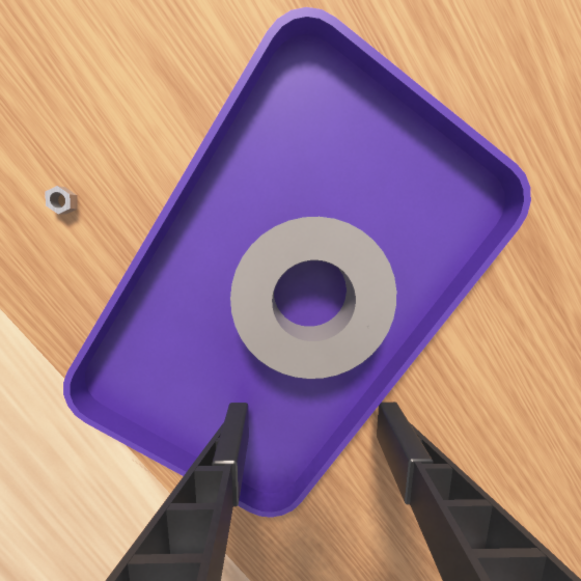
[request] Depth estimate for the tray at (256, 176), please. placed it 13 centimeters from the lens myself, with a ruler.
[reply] 13 centimeters.
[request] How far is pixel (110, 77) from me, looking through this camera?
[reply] 12.4 centimeters.
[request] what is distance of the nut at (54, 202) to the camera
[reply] 13.1 centimeters.
